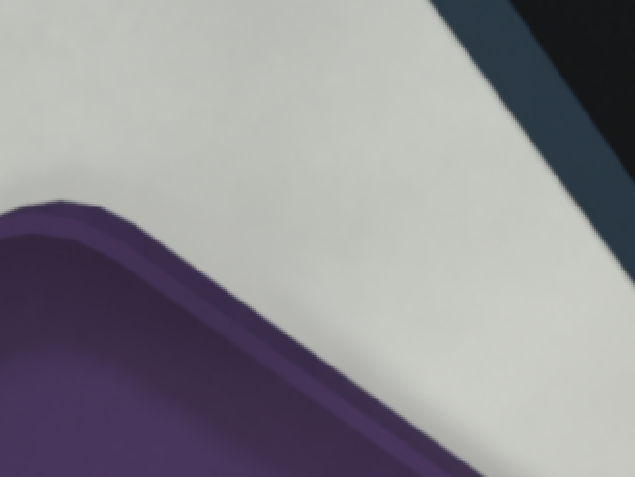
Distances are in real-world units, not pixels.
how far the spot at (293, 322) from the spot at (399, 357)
3.9 centimeters
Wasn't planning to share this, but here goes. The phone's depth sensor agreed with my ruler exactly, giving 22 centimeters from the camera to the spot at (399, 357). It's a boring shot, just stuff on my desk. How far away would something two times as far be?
44 centimeters
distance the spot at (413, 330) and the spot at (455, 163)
5.4 centimeters
